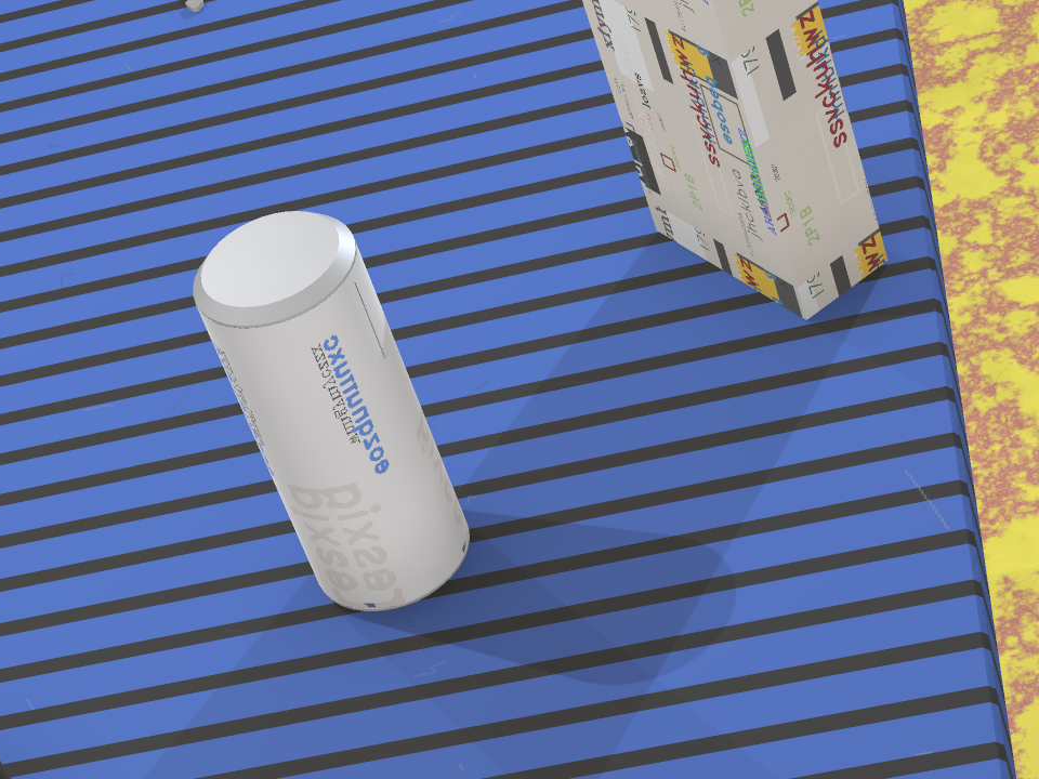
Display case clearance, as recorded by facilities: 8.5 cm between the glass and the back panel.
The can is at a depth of 105.9 cm.
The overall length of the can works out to 13.9 cm.
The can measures 5.2 cm across.
